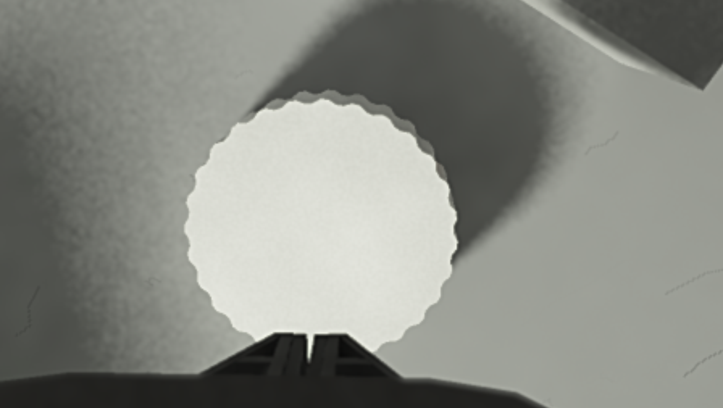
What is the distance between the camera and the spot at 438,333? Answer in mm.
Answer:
around 185 mm
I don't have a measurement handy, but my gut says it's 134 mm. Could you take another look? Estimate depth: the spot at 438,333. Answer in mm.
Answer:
around 185 mm
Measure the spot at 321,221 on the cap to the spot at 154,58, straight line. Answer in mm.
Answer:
around 53 mm
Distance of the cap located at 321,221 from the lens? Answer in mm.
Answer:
around 163 mm
